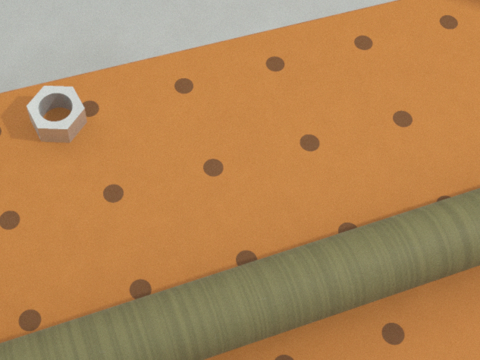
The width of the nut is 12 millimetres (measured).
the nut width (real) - 12 millimetres
